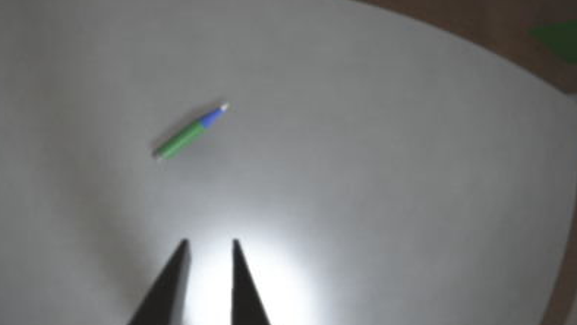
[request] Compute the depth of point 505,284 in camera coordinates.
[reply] 0.53 m
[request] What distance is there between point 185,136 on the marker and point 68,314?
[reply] 0.28 m
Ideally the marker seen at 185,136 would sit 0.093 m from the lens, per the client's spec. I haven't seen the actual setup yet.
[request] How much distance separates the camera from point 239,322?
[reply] 0.064 m
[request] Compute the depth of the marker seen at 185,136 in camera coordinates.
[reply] 0.306 m
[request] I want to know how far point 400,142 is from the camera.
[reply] 0.401 m
